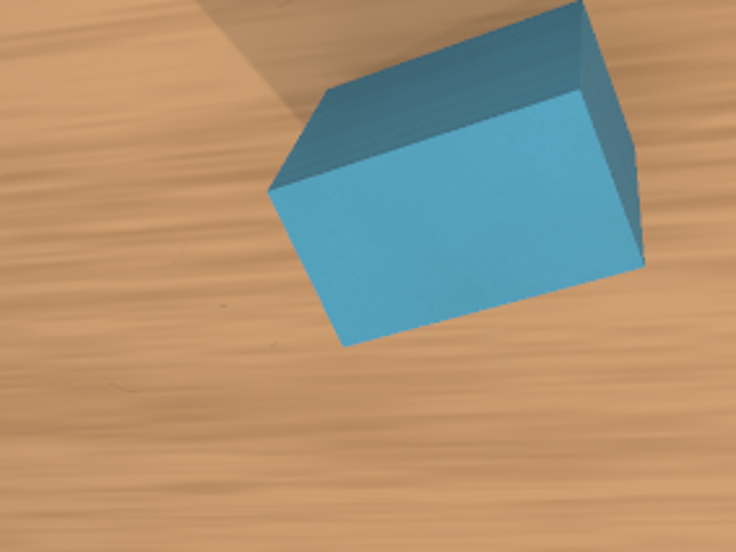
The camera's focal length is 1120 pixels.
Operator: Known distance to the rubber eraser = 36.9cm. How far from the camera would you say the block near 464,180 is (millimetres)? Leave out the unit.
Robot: 157
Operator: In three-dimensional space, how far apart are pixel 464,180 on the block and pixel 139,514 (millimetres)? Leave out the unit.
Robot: 139
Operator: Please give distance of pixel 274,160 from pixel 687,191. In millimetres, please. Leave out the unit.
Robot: 74
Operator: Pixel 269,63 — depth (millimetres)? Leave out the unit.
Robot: 199
